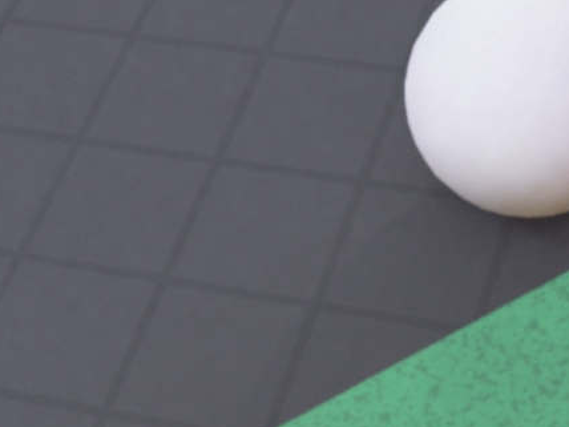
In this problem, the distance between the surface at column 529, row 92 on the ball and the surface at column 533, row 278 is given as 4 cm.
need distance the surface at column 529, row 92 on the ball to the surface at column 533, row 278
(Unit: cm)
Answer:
4
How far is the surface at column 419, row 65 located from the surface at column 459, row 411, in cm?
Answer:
7
